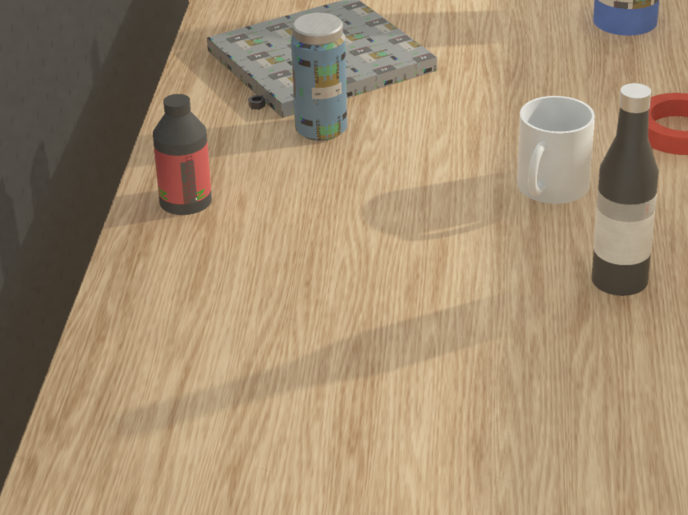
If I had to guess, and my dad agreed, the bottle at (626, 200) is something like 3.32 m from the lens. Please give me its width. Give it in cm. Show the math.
Distance: about 165.2 cm
Opposite edges: (598, 187), (656, 192)
Size in pixels = sqrt((656 - 598)^2 + (192 - 187)^2) = 58 px
Focal length: about 1620 px
Real size = distance * size in pixels / focal length = 165.2 * 58 / 1620 = 5.9 cm
